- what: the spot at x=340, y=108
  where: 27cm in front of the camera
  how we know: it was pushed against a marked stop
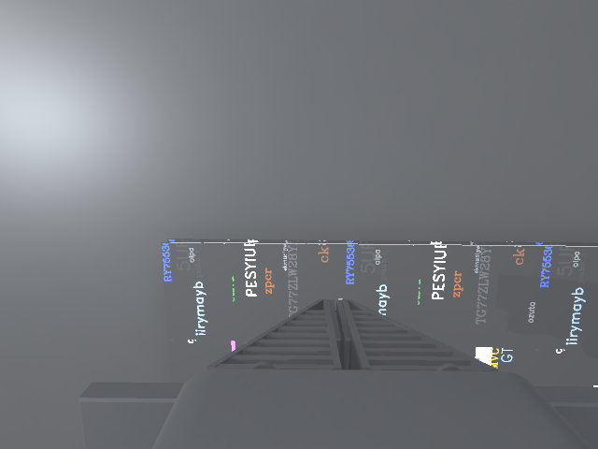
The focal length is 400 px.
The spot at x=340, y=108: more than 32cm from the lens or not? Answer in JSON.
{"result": false}
